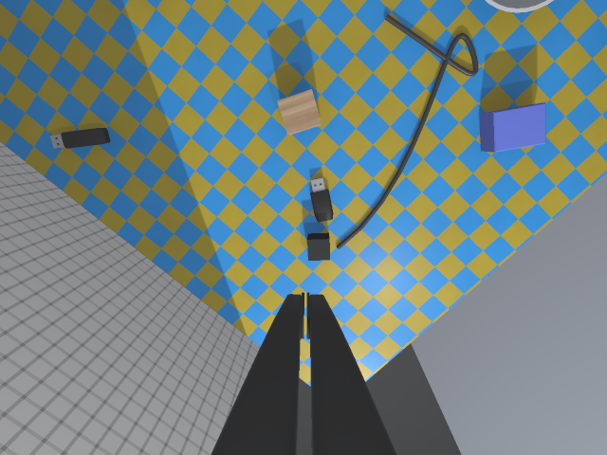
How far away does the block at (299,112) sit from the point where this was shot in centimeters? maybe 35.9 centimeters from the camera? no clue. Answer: 28
